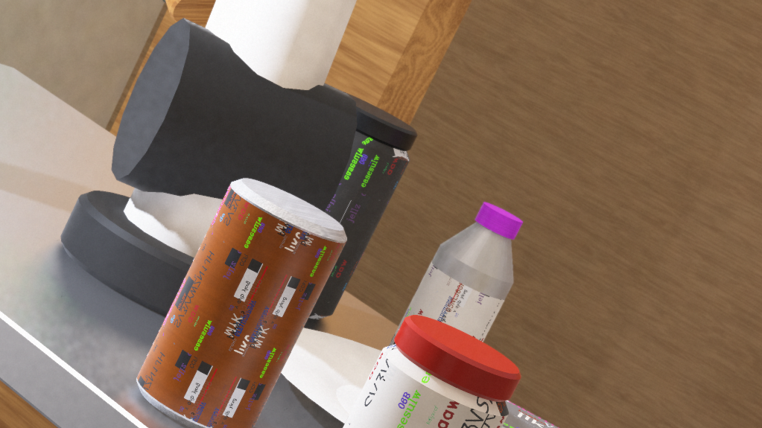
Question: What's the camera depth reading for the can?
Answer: 102.8 cm

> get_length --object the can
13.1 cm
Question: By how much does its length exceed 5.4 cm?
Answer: 7.7 cm

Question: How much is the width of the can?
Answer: 6.5 cm

